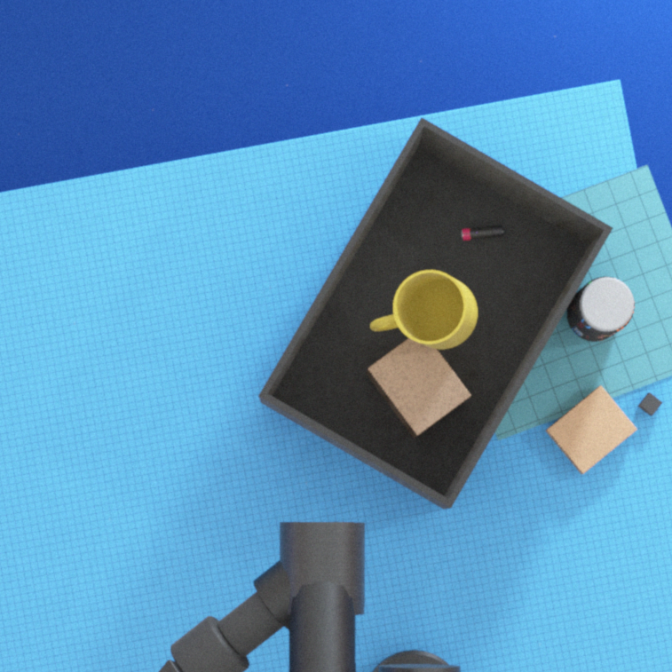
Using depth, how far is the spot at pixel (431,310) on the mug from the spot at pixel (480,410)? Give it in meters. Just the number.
0.17
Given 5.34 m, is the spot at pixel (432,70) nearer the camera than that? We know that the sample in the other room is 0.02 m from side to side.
yes
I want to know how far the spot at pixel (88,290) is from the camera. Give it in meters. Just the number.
3.35
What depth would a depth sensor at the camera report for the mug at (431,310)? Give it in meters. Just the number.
3.24
